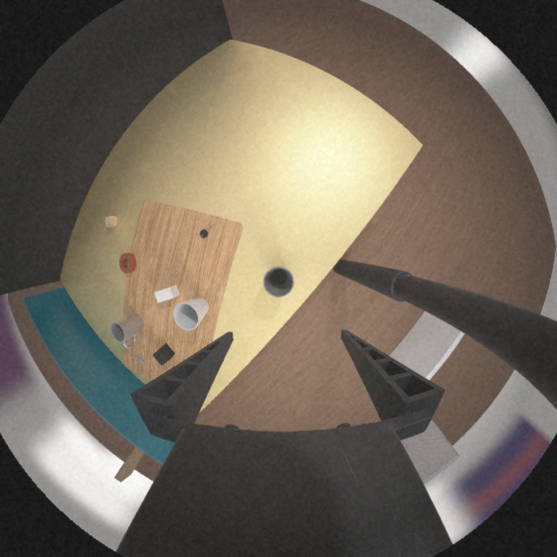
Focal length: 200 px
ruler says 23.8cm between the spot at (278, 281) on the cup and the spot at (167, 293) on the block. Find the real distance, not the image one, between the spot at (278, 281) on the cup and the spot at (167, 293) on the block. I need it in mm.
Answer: 238mm
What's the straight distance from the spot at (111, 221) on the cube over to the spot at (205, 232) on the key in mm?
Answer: 275mm
